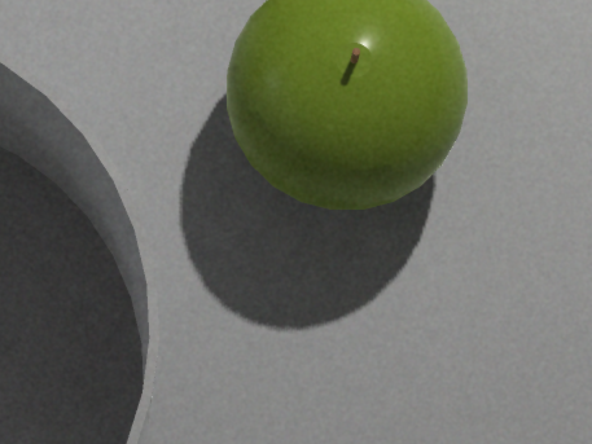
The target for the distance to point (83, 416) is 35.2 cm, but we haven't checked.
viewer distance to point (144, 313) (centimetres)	81.1
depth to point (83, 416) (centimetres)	86.7
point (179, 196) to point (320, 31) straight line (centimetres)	9.5
